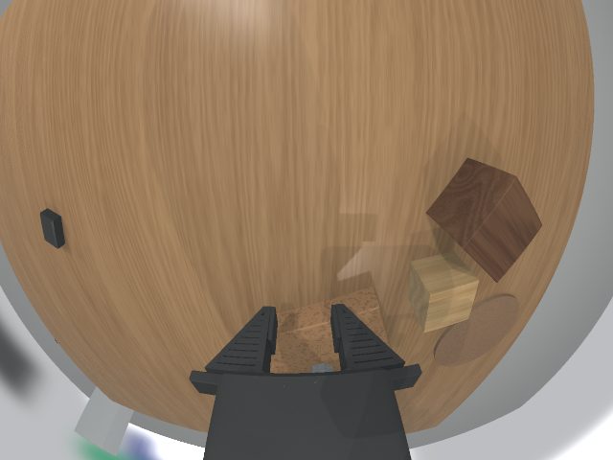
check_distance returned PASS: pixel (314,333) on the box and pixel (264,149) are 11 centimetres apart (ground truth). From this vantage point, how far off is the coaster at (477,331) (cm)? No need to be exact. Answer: 17 centimetres.
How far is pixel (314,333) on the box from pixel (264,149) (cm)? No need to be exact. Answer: 11 centimetres.
